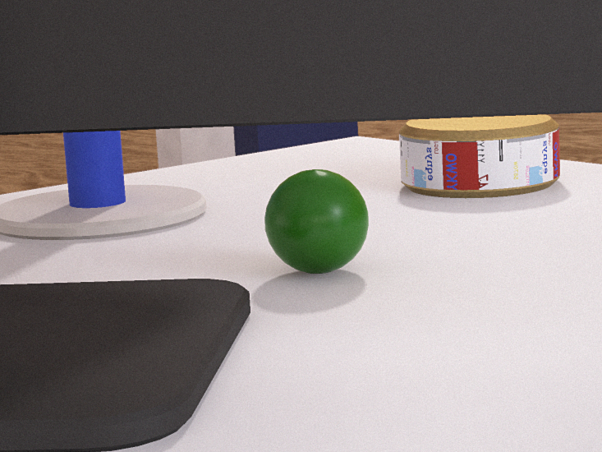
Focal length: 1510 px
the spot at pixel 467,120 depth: 80.2 cm
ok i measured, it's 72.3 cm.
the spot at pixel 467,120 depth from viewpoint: 72.3 cm
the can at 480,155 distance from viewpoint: 68.6 cm
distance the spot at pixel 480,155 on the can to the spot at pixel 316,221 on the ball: 16.8 cm
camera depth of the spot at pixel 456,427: 38.2 cm
